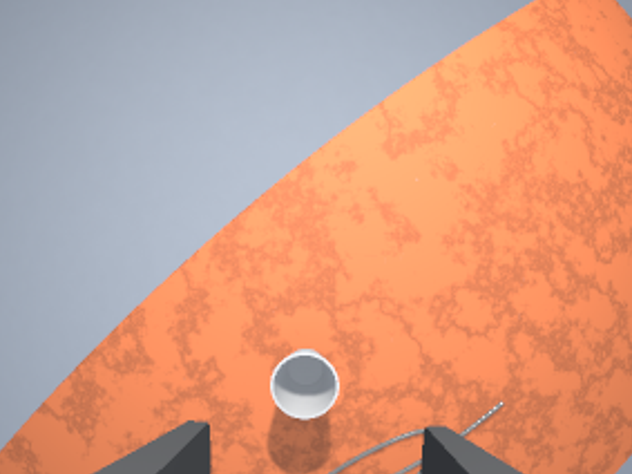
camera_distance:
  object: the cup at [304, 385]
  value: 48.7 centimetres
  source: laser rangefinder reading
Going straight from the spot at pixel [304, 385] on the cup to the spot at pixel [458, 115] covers 41.6 centimetres.
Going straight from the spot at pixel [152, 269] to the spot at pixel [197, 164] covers 41.7 centimetres.
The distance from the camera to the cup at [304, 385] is 48.7 centimetres.
